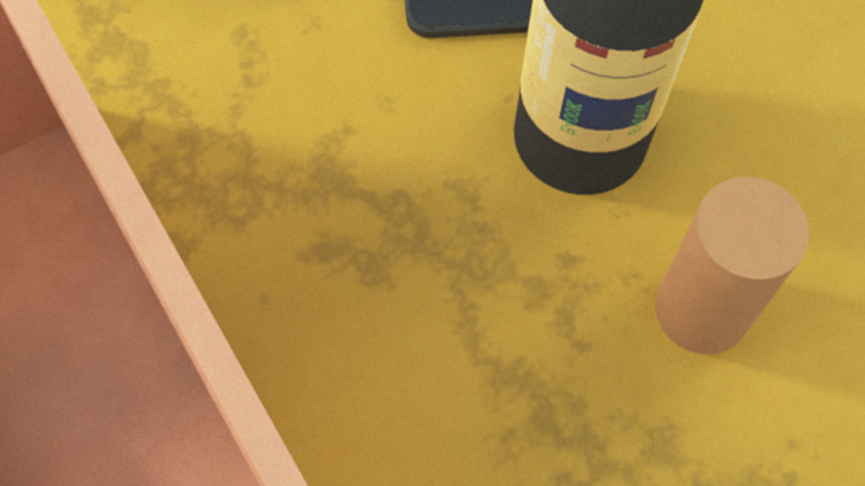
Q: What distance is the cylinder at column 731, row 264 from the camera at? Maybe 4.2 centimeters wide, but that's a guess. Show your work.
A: Real span ≈ 3.8 cm
Edge pixels: (682, 242), (777, 290)
Span in the image = √((777 − 682)² + (290 − 242)²) = 106 px
Focal length ≈ 1230 px
Depth = focal length × real span / span in the image = 1230 × 3.8 / 106 = 44.1 cm
